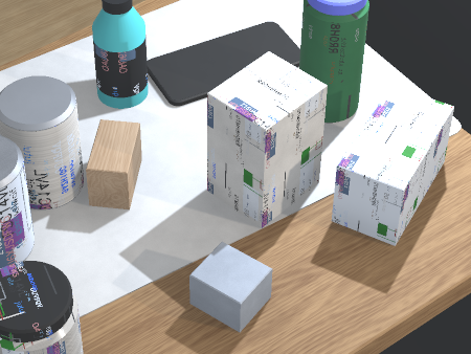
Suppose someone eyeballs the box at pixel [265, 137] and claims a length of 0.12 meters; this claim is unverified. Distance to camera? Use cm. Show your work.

Physical span ≈ 15.7 cm
Endpoints: (256, 223), (270, 53)
Span in the image = sqrt((270 - 256)^2 + (223 - 53)^2) = 171 px
Focal length ≈ 1210 px
Depth = focal length * physical span / span in the image = 1210 * 15.7 / 171 = 111.1 cm
